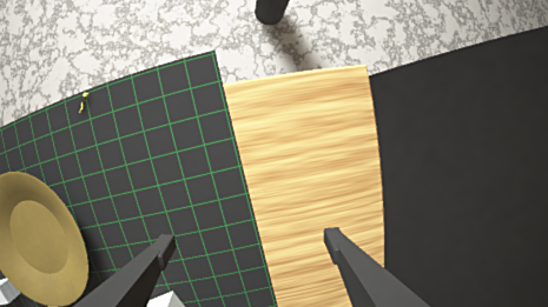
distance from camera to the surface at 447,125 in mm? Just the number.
297
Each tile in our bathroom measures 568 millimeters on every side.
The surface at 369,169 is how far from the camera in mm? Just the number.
258
